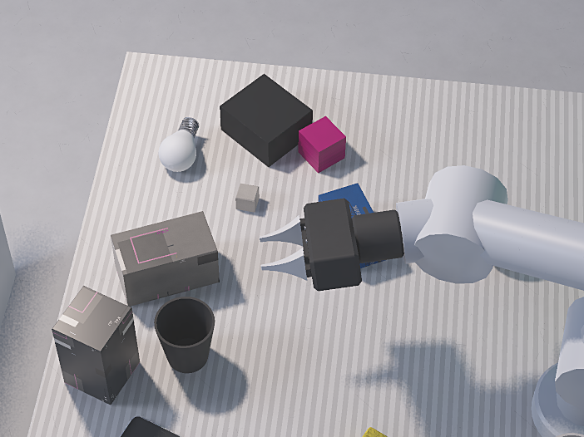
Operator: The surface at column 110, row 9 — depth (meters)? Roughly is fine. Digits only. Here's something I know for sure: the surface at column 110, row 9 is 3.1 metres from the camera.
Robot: 3.1
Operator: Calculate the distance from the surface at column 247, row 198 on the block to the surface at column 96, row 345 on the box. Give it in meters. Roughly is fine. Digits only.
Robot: 0.4
